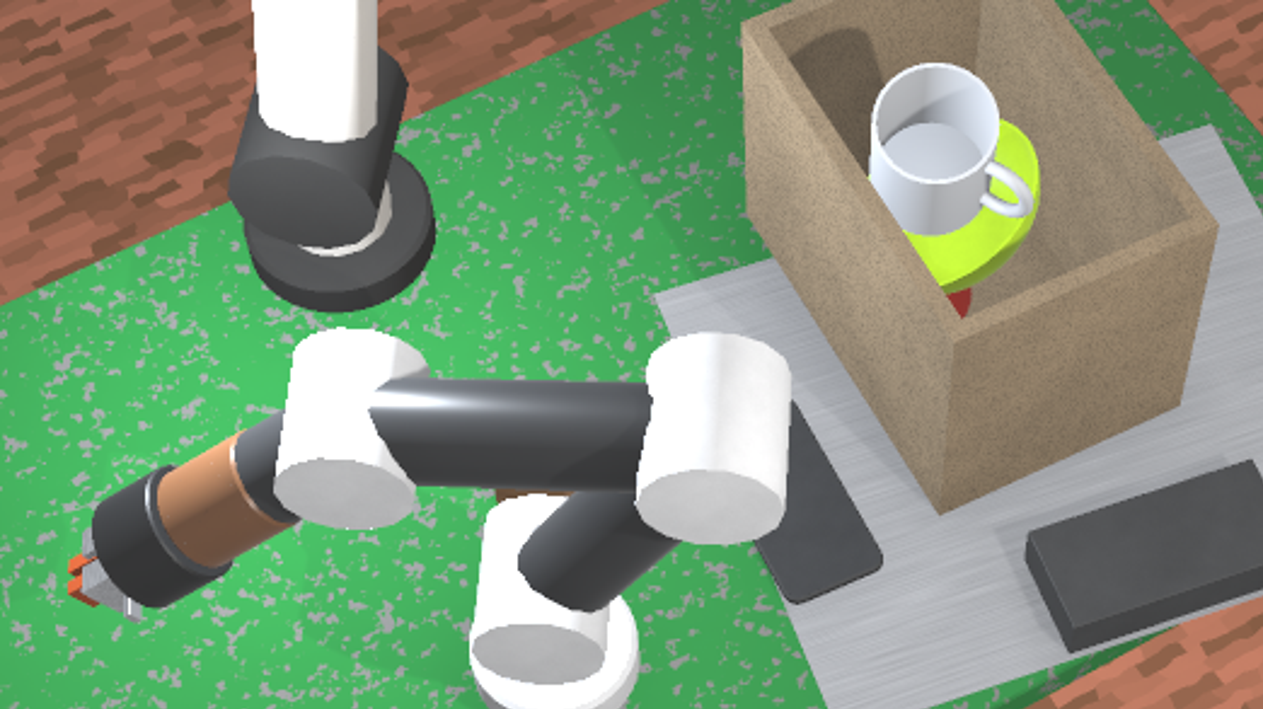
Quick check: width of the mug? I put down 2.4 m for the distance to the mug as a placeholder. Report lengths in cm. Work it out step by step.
Distance ≈ 189.2 cm
Edges: (873, 179), (999, 129)
Apparent size = √((999 − 873)² + (179 − 129)²) = 136 px
Focal length ≈ 2800 px
Real size = distance × apparent size / focal length = 189.2 × 136 / 2800 = 9.2 cm
